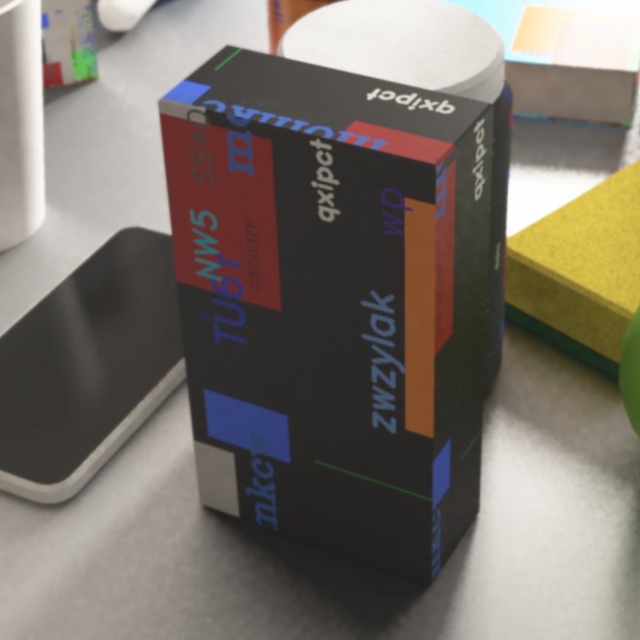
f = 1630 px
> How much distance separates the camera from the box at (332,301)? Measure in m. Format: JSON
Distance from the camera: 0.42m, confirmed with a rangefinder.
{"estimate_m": 0.42}
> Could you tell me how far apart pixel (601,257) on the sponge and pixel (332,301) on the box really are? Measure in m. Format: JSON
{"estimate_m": 0.15}
